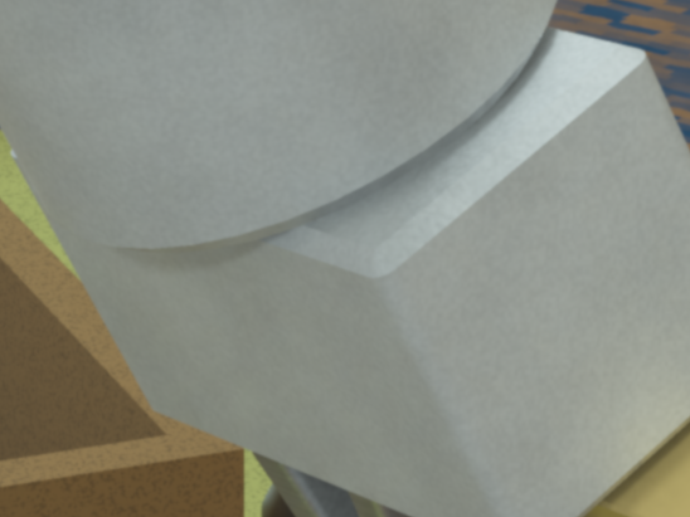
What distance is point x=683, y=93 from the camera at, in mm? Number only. 4508
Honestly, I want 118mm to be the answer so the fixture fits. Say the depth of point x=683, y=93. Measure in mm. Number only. 4508
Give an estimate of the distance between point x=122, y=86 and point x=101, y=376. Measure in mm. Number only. 551
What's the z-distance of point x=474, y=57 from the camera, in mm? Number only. 487
